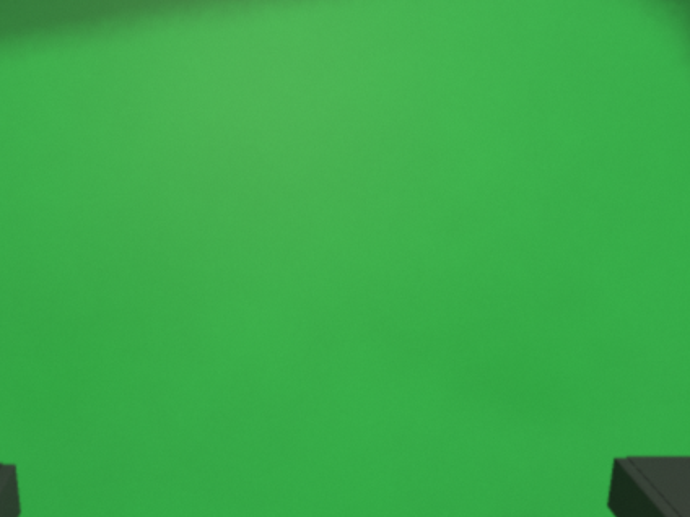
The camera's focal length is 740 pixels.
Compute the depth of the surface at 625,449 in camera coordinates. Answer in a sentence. The surface at 625,449 sits about 15 centimetres away.
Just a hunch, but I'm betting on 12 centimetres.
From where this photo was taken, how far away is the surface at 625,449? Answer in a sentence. The camera is 15 centimetres from the surface at 625,449.
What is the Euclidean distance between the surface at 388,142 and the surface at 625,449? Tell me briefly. Straight line: 8 centimetres.
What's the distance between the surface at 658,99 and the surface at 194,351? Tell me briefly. ~9 centimetres
